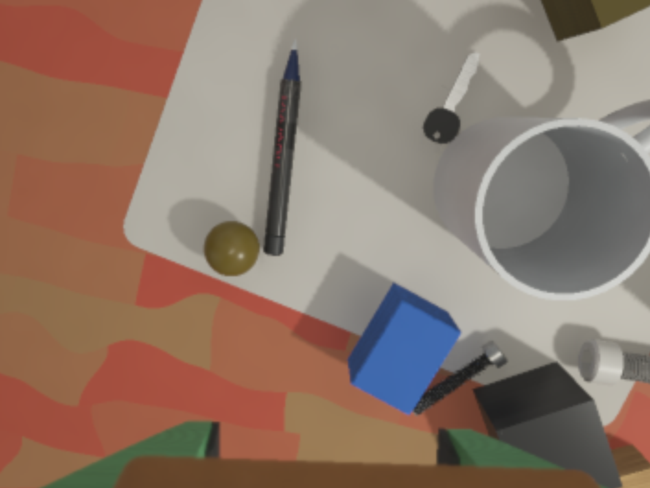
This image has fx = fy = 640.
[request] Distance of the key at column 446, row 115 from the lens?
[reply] 14.3 in.
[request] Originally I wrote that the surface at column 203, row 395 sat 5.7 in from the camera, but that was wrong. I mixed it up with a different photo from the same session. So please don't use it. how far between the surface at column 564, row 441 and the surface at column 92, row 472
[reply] 11.6 in.
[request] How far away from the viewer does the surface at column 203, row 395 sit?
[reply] 15.7 in.
